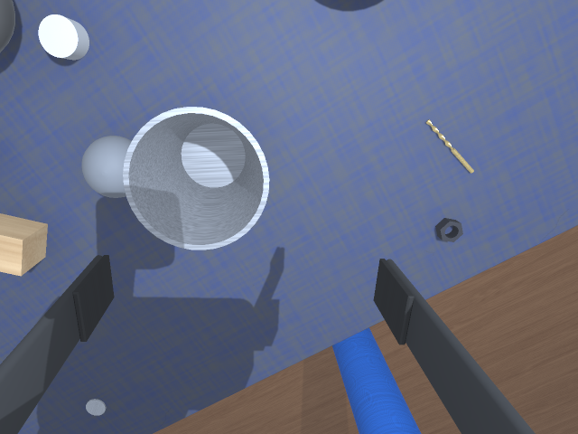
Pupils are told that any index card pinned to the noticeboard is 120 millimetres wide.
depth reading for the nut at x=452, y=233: 304 millimetres
